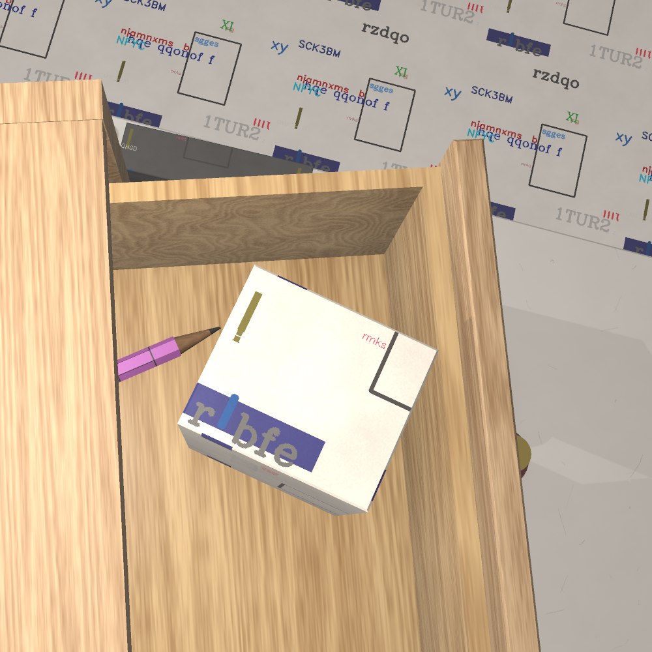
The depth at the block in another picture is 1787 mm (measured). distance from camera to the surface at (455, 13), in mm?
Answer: about 2057 mm
